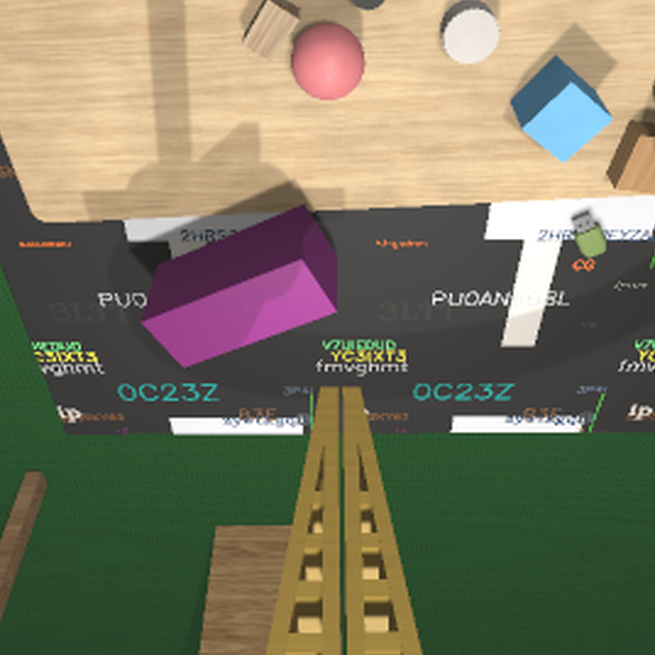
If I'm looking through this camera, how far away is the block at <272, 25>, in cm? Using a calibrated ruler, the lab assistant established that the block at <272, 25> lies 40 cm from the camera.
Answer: 40 cm
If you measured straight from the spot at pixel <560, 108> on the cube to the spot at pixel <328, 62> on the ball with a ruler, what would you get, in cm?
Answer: ~14 cm
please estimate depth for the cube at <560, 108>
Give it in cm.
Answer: ~41.2 cm
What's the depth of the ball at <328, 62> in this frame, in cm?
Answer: ~39 cm
